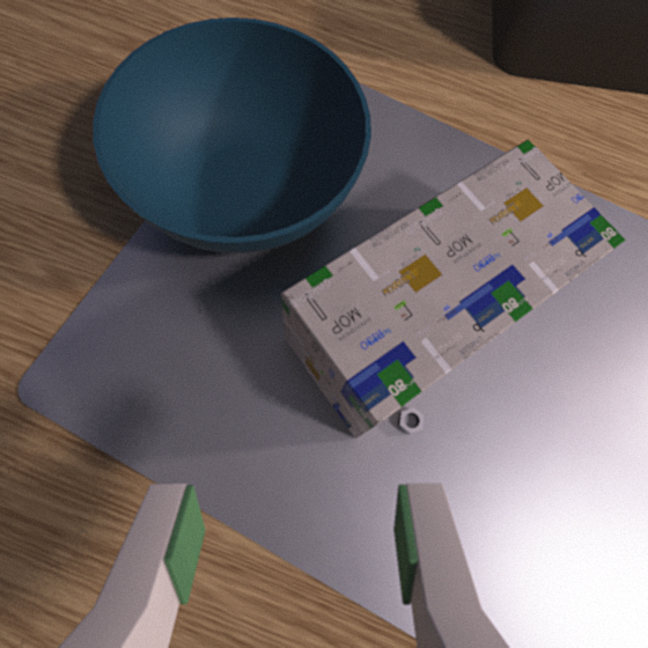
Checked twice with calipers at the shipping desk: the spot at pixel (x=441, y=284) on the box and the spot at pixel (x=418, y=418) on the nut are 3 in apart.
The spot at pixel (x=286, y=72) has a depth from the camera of 10 in.
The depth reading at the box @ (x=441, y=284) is 8 in.
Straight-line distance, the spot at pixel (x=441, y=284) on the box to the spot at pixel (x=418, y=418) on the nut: 3 in.
